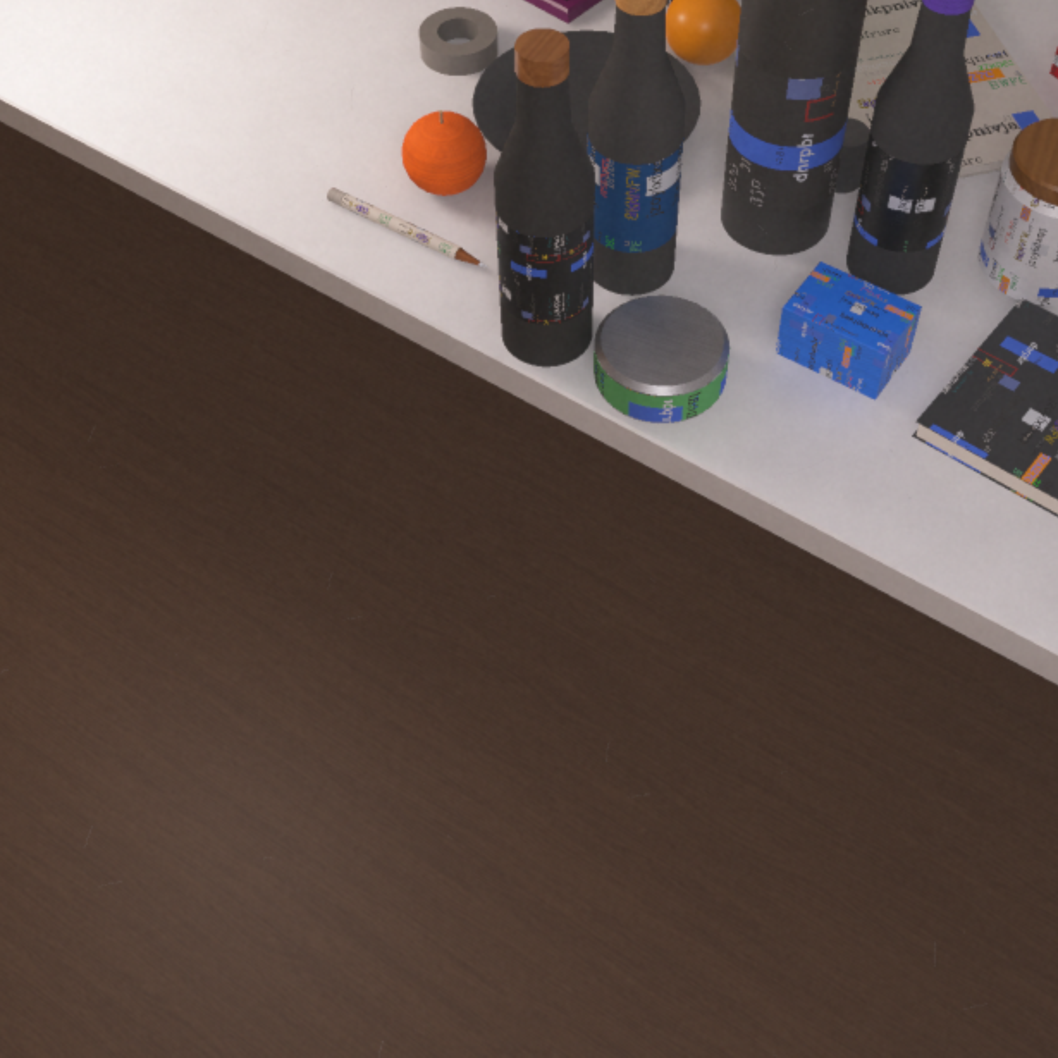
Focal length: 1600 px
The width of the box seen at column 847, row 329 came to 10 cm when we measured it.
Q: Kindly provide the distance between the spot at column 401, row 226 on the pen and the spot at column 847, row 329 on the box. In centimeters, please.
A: 38.7 cm.
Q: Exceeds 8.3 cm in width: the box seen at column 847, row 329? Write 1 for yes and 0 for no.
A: 1
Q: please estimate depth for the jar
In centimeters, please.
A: 121.4 cm.
